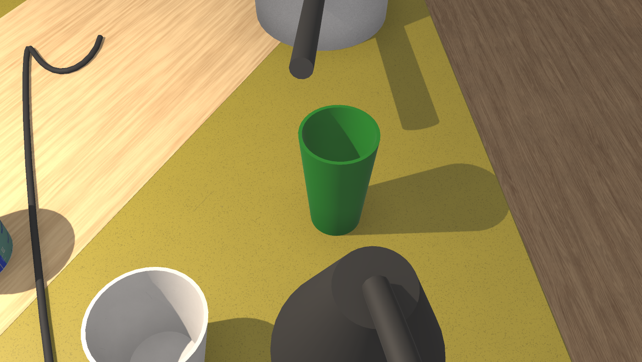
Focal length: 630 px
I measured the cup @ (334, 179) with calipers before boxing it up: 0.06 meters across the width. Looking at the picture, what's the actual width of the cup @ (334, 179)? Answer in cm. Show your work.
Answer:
Actual size = 6.0 cm (given)
There's nothing to calculate: the width is 6.0 cm.
